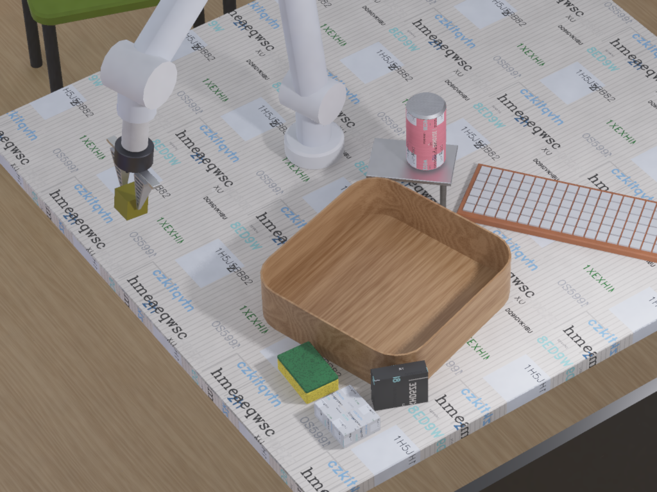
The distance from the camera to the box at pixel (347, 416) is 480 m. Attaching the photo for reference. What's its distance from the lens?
480 m can't be right. It looks like about 3.95 m.

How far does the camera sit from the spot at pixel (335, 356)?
4.05 m

